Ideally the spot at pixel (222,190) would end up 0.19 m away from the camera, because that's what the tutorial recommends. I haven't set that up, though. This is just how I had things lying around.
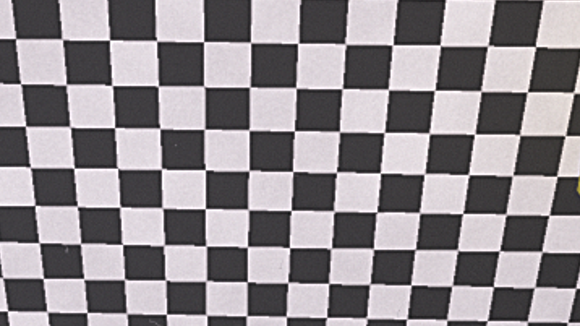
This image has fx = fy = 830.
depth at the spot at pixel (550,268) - 0.222 m
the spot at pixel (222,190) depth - 0.21 m
